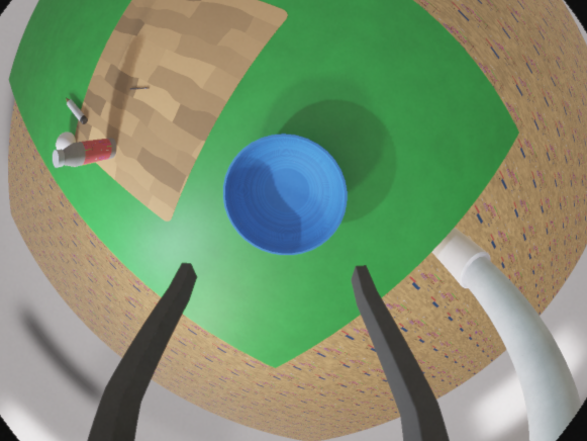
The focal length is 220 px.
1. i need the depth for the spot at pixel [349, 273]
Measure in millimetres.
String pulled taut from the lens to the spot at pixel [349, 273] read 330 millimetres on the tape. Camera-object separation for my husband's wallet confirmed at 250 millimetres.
330
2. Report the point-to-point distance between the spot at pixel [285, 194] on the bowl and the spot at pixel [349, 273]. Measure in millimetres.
159
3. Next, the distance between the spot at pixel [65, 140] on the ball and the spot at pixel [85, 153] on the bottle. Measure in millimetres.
158
